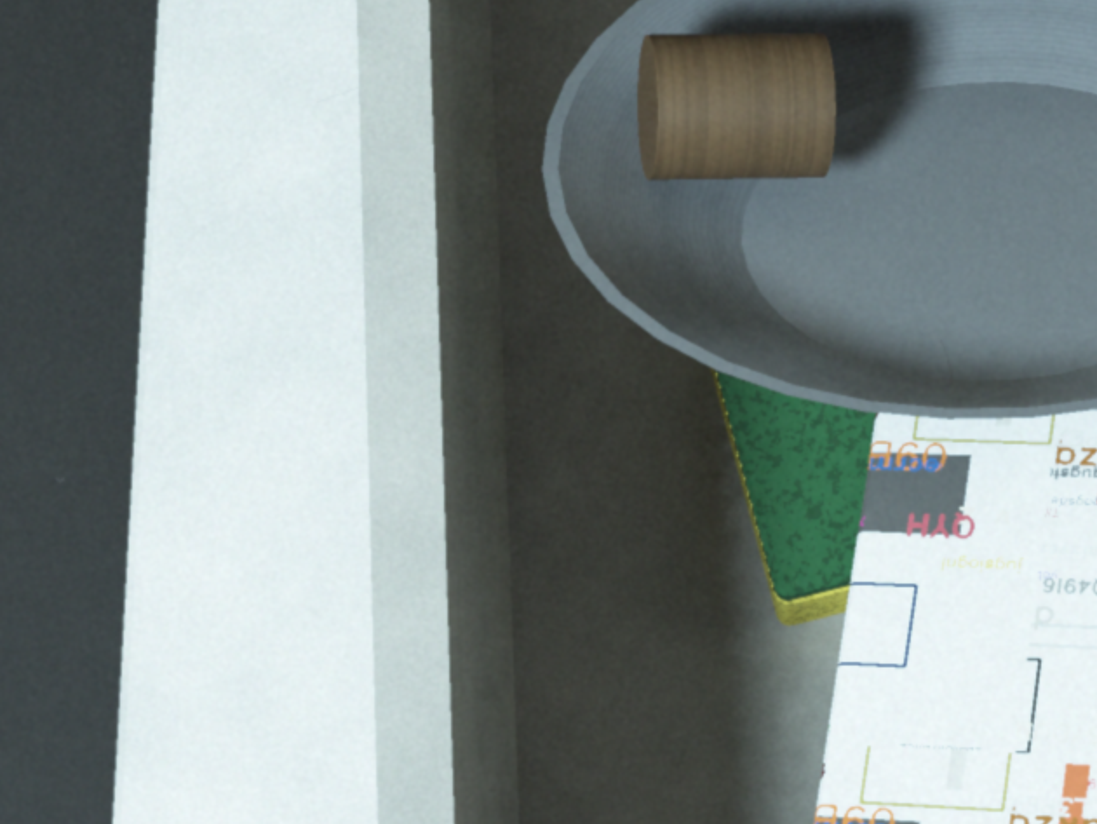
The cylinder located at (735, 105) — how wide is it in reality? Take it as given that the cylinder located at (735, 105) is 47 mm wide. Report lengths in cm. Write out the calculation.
True span: about 4.7 cm (from the question)
There's nothing to calculate: the width is 4.7 cm.
